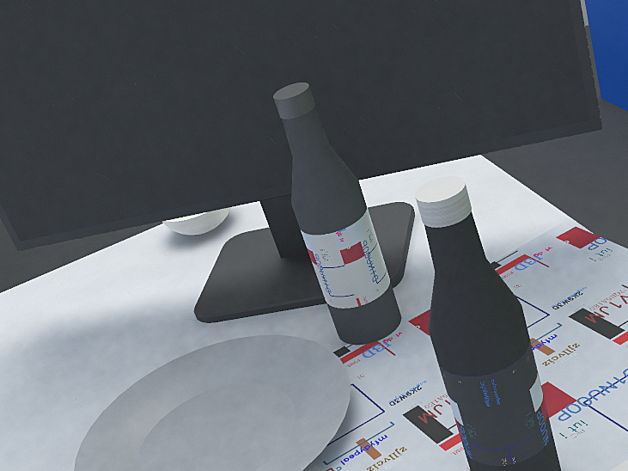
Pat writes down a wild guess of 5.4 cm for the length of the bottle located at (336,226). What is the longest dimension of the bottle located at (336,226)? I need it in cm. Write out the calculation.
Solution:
Depth ≈ 88.1 cm
Endpoints: (289, 85), (374, 341)
Span in pixels = √((374 - 289)² + (341 - 85)²) = 270 px
Focal length ≈ 1050 px
True span = depth × span in pixels / focal length = 88.1 × 270 / 1050 = 22.7 cm
